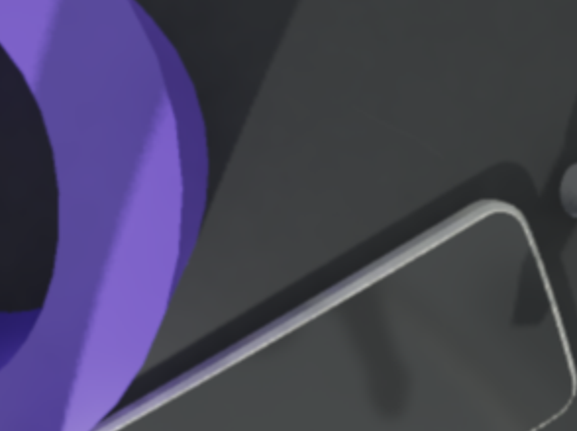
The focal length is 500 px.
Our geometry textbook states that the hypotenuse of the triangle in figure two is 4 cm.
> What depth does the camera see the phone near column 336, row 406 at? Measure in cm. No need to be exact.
About 12 cm.
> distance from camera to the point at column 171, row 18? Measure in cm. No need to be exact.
About 11 cm.
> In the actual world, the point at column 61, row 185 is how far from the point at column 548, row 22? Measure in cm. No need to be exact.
About 13 cm.
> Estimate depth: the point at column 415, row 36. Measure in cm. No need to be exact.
About 12 cm.
